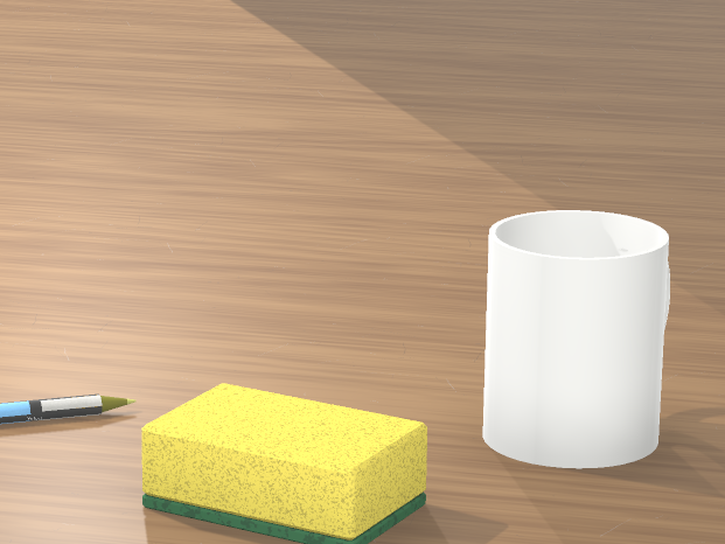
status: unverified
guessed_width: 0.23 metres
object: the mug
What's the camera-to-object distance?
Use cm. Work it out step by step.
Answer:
True size ≈ 8.3 cm
Edge pixels: (485, 336), (661, 341)
Size in pixels = √((661 − 485)² + (341 − 336)²) = 176 px
Focal length ≈ 2800 px
Depth = focal length × true size ÷ size in pixels = 2800 × 8.3 ÷ 176 = 132.0 cm
